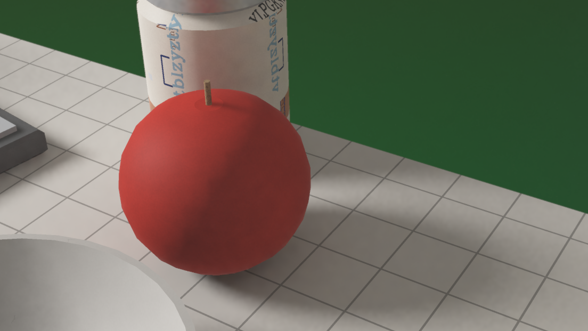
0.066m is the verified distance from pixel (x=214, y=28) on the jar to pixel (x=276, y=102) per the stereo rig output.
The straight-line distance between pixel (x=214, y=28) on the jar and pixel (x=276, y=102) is 0.066m.
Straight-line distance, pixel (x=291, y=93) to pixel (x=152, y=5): 2.467m.
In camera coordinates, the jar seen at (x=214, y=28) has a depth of 0.473m.
